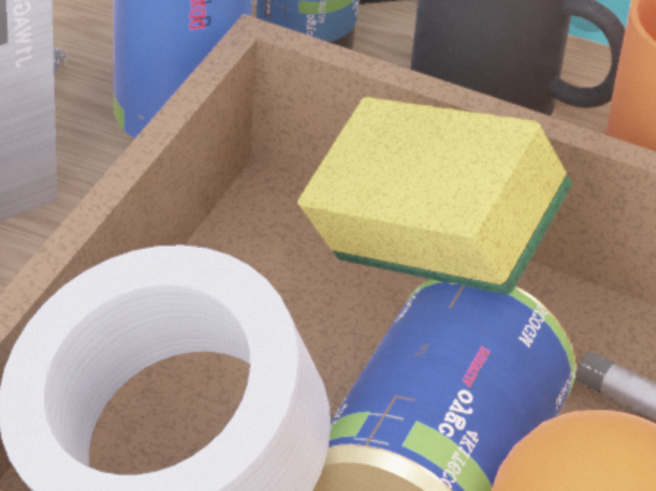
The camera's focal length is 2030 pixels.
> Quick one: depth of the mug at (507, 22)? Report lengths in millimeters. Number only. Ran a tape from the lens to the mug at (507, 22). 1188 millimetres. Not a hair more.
1188
